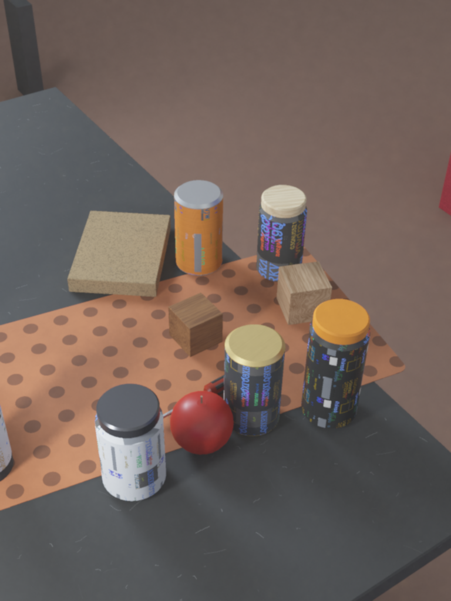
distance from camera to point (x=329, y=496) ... 36.1 inches.
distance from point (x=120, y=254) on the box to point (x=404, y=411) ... 17.7 inches.
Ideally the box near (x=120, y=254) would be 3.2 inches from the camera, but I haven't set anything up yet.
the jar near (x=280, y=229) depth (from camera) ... 44.1 inches.
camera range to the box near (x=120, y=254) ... 46.8 inches.
